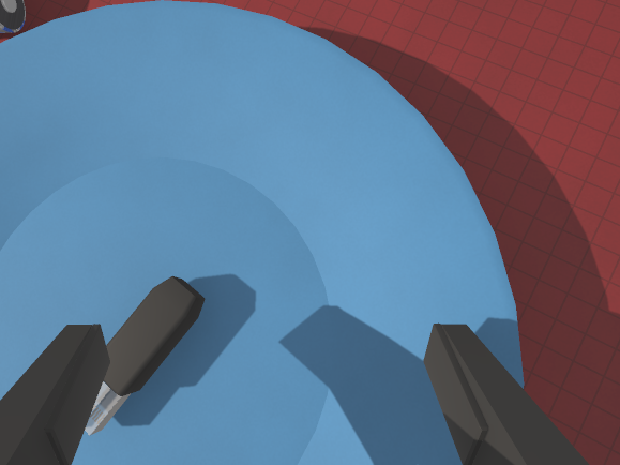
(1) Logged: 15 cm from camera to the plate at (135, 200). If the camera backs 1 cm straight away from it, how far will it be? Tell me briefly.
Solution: It works out to 16 cm.
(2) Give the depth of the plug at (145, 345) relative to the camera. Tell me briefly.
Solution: That's 12.6 cm.
